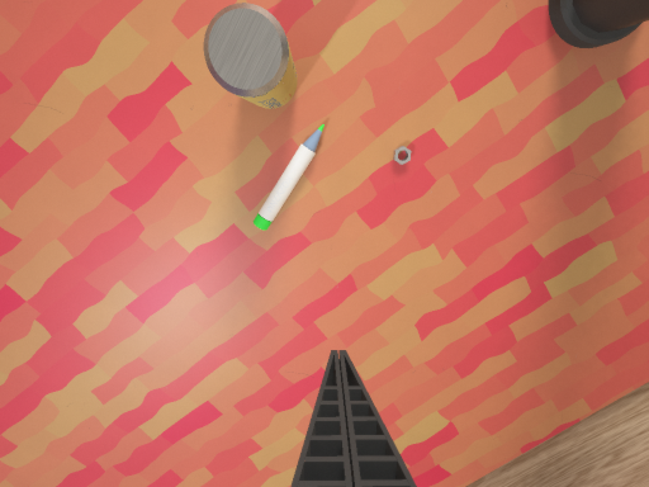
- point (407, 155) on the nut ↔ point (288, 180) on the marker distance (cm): 12
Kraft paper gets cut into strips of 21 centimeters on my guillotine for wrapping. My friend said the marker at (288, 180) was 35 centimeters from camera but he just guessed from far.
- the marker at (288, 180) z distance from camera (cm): 36
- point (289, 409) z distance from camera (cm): 47
